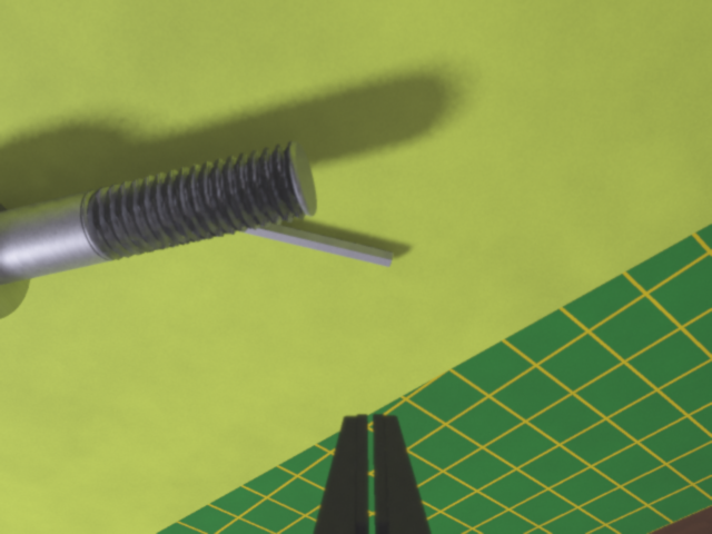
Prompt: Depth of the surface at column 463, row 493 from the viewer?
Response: Close to 261mm.

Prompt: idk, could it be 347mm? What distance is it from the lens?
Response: About 261mm from the camera.

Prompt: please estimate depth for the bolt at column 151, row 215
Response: About 139mm from the camera.

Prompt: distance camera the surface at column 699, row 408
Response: I'd estimate 226mm.

